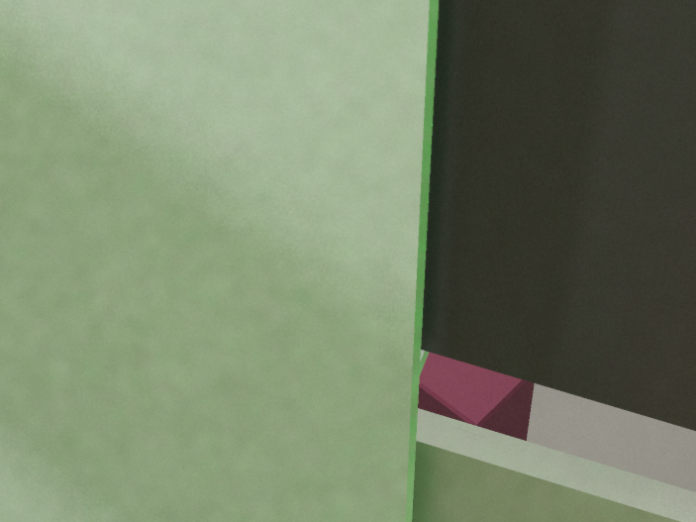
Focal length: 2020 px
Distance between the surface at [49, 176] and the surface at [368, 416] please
84 millimeters.
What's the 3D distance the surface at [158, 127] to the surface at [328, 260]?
41 millimeters.
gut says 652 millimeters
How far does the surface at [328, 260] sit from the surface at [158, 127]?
41 millimeters.
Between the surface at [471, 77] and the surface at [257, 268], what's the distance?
70 millimeters.
